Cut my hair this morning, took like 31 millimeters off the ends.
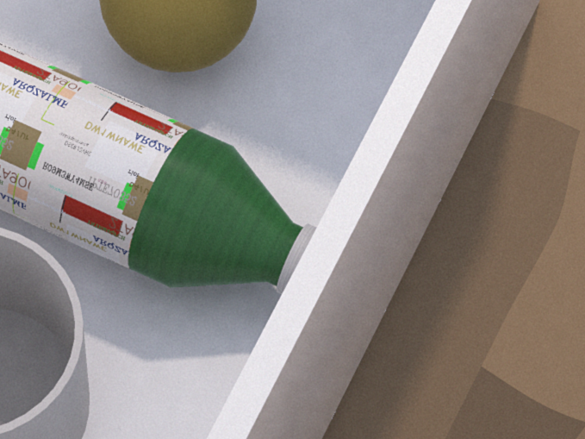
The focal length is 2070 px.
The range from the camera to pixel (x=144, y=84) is 890 millimeters.
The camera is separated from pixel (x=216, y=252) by 807 millimeters.
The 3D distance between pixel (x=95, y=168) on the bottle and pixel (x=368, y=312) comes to 121 millimeters.
